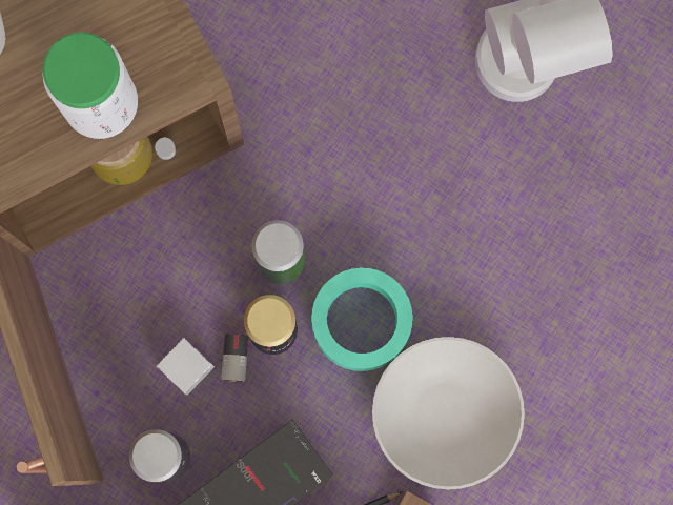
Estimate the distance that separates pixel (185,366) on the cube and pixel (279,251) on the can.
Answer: Looks like 0.18 m.
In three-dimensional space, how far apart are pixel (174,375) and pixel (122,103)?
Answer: Just about 0.4 m.
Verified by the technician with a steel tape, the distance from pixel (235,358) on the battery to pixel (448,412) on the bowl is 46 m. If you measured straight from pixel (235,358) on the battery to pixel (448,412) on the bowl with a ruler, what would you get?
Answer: That 46 m doesn't fit this picture. I'd estimate 0.24 m.
